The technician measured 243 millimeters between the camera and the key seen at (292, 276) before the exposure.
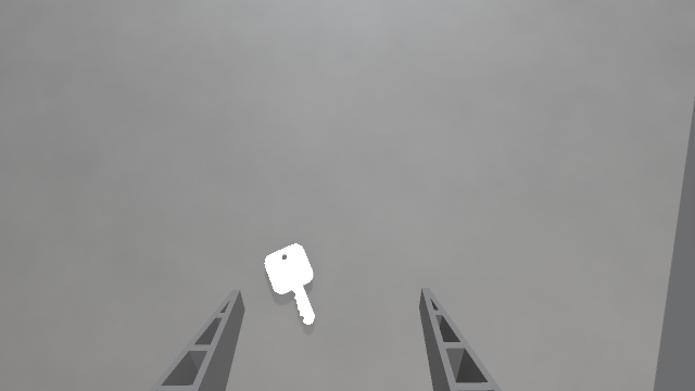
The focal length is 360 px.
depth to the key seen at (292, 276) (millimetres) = 243
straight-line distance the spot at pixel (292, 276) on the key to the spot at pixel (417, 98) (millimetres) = 168
